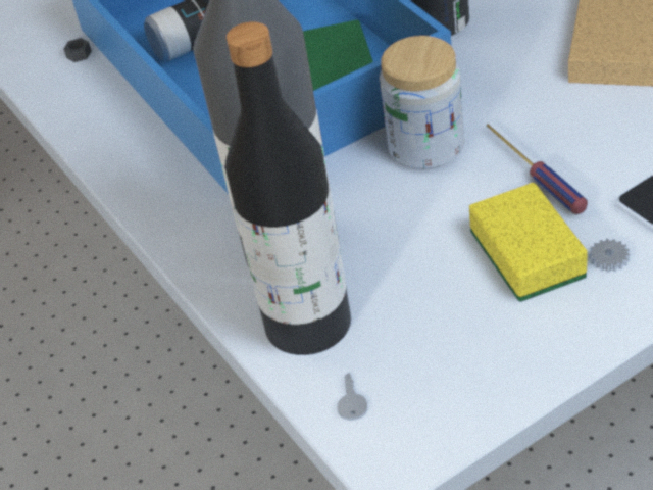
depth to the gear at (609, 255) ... 109cm
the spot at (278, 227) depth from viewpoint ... 96cm
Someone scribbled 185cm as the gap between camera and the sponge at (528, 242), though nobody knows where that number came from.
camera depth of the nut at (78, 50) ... 141cm
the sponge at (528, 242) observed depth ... 107cm
